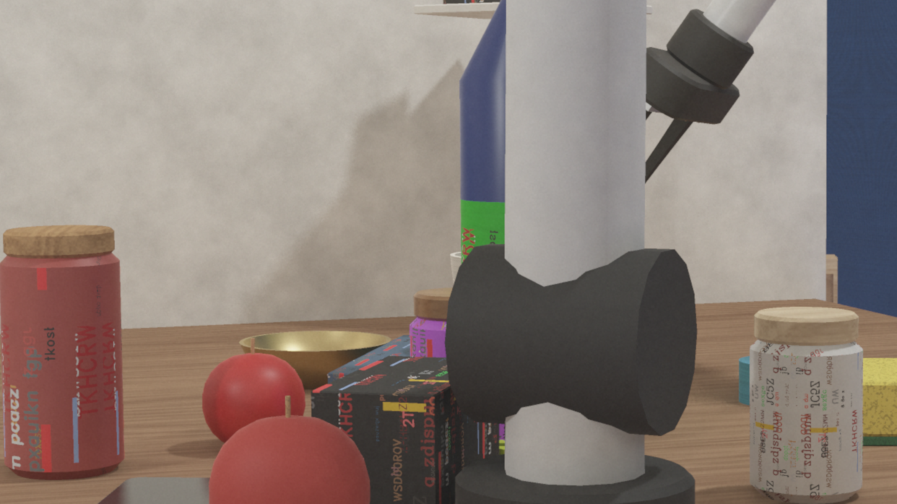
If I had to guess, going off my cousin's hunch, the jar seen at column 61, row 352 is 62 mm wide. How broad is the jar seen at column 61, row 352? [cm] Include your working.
Depth ≈ 112.9 cm
Opposite edges: (1, 354), (121, 350)
Apparent size = √((121 - 1)² + (354 - 350)²) = 120 px
Focal length ≈ 1900 px
Real size = depth · apparent size / focal length = 112.9 · 120 / 1900 = 7.1 cm
